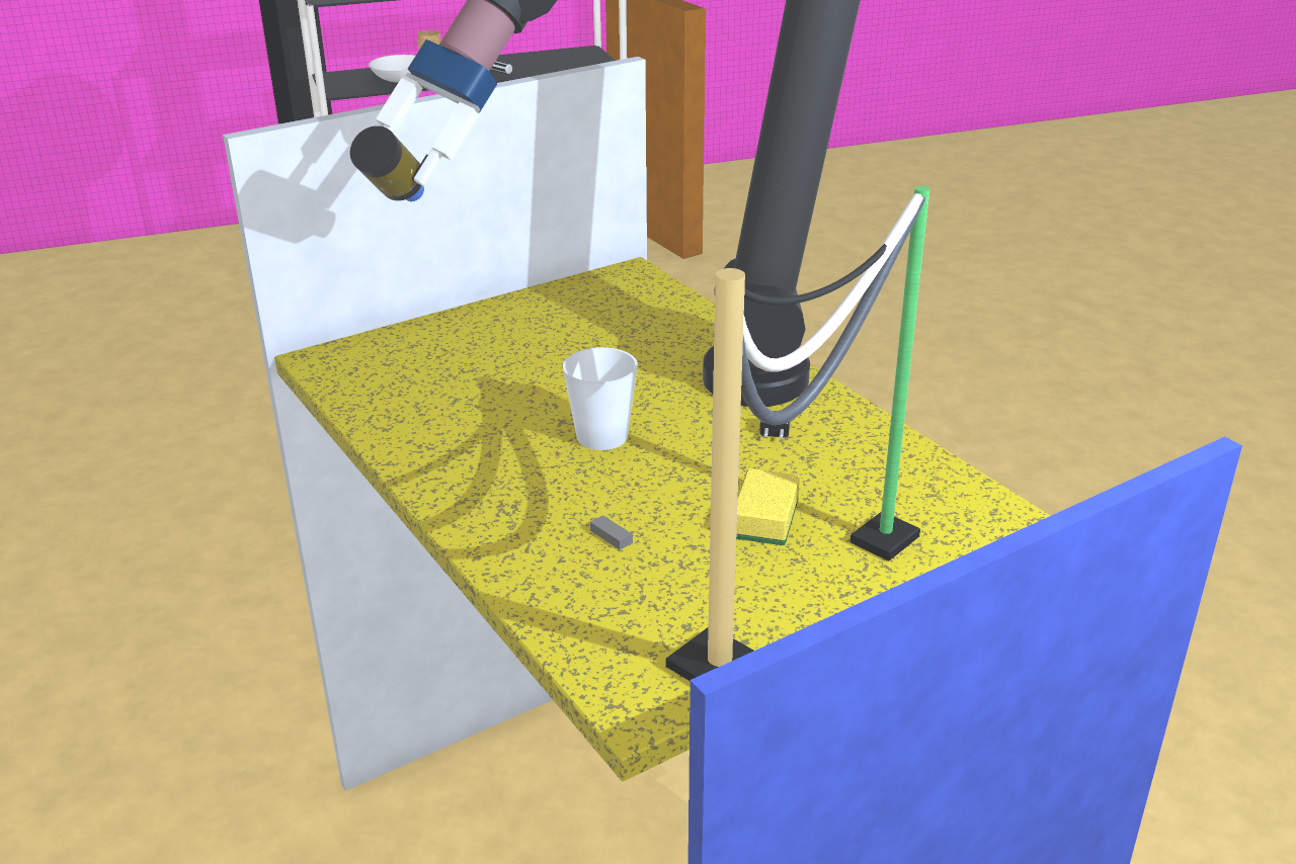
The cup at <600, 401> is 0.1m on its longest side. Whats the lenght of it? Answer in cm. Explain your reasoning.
Physical size ~ 10.0 cm, as given
Answer: 10.0 cm
